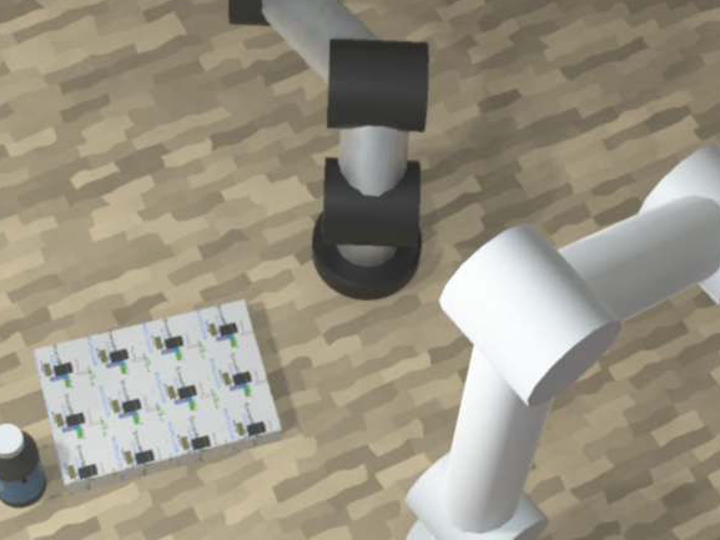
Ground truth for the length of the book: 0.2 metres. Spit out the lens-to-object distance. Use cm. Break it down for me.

True size ≈ 20.0 cm (from the question)
Edges: (50, 422), (263, 369)
Size in pixels = √((263 - 50)² + (422 - 369)²) = 219 px
Focal length ≈ 1970 px
Distance from the camera = focal length · true size / size in pixels = 1970 · 20.0 / 219 = 179.9 cm
